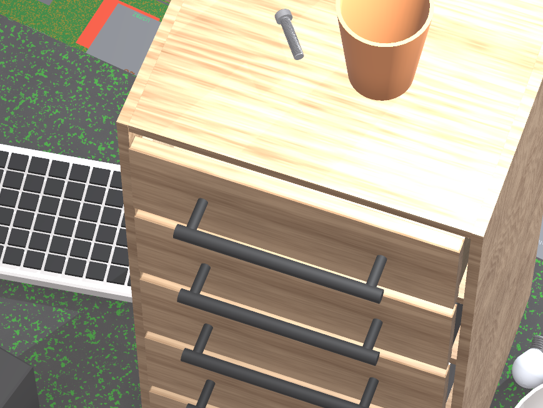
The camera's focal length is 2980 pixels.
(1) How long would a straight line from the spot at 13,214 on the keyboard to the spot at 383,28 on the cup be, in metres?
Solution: 0.62
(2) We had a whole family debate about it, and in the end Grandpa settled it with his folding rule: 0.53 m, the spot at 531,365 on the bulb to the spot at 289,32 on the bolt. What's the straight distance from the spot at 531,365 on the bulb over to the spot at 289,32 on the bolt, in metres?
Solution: 0.53
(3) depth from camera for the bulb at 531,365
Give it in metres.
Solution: 2.57
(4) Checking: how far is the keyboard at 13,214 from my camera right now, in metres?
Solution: 2.67
